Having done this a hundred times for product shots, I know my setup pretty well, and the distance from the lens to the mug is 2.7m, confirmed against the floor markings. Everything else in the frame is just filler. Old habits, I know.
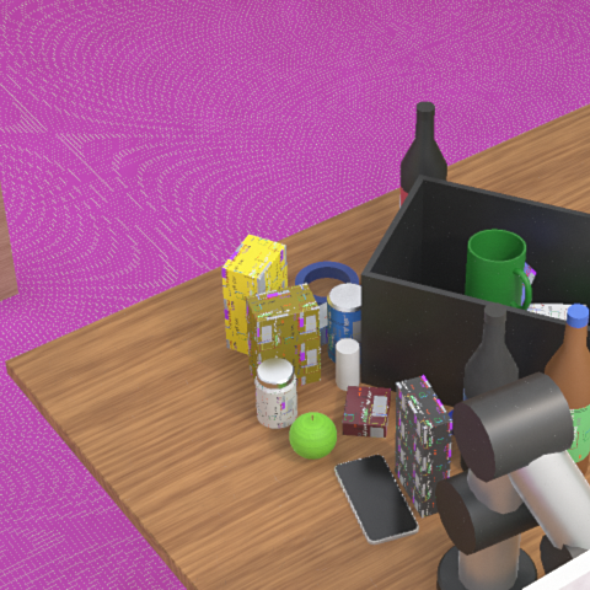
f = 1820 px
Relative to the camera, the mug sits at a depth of 2.7m.
